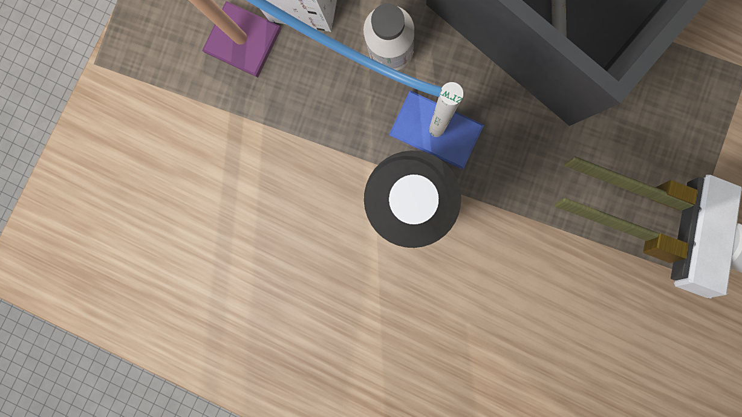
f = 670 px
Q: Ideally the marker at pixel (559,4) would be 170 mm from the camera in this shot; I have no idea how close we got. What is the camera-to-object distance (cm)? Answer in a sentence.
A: Along the camera's viewing axis, the marker at pixel (559,4) is 69.3 cm out.
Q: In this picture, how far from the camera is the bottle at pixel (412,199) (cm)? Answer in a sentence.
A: The depth at the bottle at pixel (412,199) is 40.4 cm.
